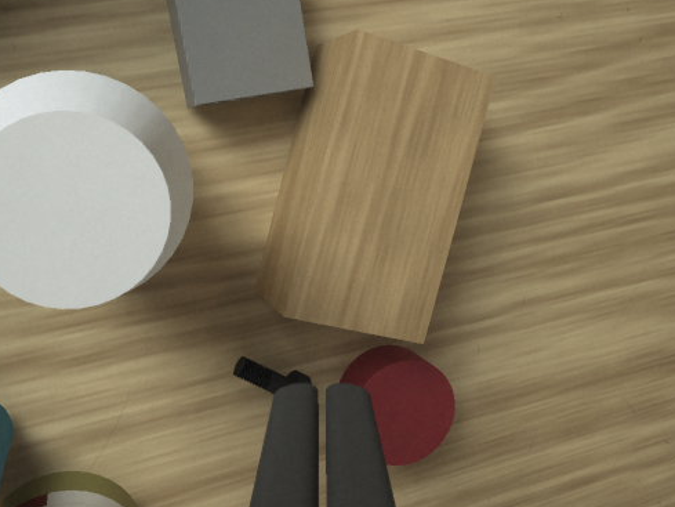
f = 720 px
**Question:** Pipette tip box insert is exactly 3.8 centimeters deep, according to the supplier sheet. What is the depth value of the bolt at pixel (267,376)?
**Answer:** 26.2 centimeters

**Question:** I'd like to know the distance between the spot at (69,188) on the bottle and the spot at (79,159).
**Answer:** 0.5 centimeters

